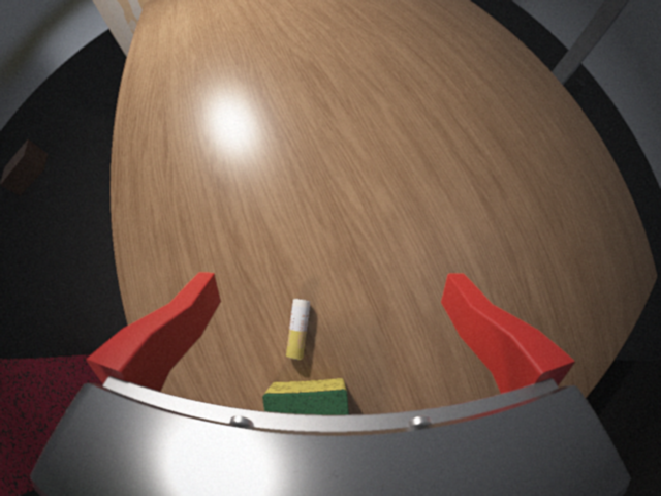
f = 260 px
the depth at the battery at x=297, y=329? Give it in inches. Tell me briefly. The battery at x=297, y=329 sits 8.1in from the camera.
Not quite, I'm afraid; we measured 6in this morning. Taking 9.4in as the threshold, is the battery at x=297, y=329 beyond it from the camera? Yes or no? No
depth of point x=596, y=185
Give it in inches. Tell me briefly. The distance between the lens and point x=596, y=185 is 7.9in.
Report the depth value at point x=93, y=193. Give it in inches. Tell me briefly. The distance from the camera to point x=93, y=193 is 33.3in.
